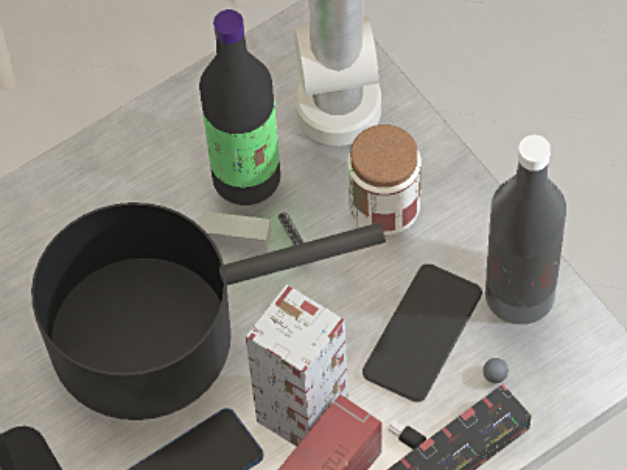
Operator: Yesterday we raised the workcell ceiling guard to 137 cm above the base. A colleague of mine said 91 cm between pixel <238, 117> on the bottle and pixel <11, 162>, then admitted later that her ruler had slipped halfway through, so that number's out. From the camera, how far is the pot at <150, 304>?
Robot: 245 cm
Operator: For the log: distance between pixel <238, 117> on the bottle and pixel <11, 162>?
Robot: 109 cm
